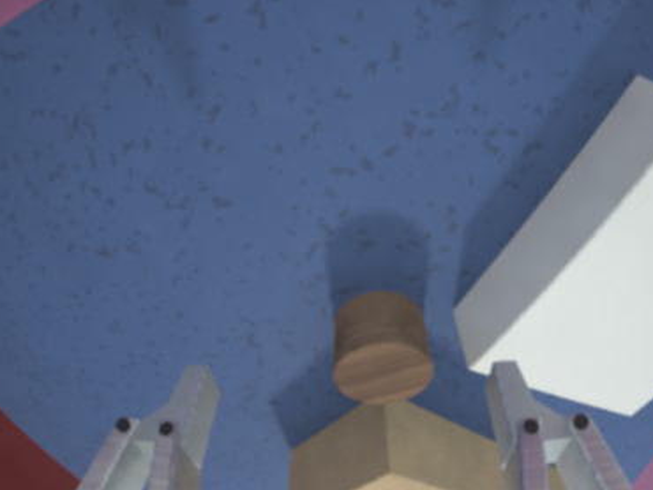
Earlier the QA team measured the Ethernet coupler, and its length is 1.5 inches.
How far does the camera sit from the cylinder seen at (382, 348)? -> 6.4 inches
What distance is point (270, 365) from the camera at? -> 8.6 inches
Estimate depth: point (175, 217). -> 6.7 inches
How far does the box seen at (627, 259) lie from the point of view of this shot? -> 5 inches
